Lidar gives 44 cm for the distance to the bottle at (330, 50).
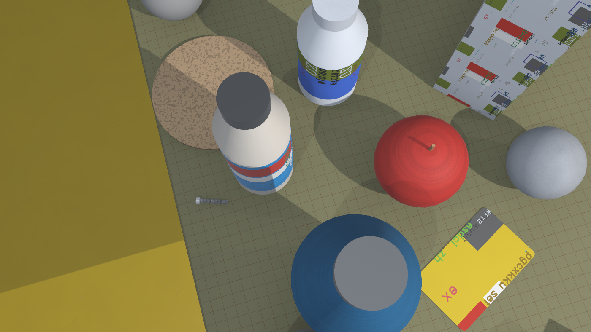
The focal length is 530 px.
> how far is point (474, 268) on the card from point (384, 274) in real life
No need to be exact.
28 cm
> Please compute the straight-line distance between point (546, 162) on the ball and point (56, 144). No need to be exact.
I get 127 cm.
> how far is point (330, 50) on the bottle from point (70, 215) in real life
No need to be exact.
I get 111 cm.
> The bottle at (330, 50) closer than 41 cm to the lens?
No
